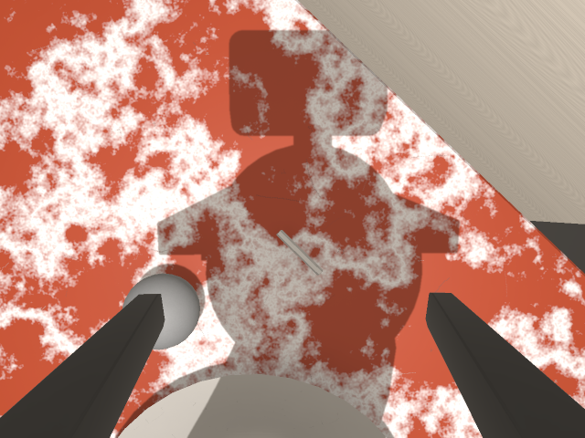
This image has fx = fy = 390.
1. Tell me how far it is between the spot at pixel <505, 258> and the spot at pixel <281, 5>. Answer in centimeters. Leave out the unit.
22.1
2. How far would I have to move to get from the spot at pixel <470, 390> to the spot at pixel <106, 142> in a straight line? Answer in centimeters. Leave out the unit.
25.4
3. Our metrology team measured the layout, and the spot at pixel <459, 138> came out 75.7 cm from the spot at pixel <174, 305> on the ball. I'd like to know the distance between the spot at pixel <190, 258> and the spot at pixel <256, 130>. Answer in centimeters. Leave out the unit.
9.5
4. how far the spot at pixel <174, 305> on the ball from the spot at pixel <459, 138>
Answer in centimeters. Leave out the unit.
75.7
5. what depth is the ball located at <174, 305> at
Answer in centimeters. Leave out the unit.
22
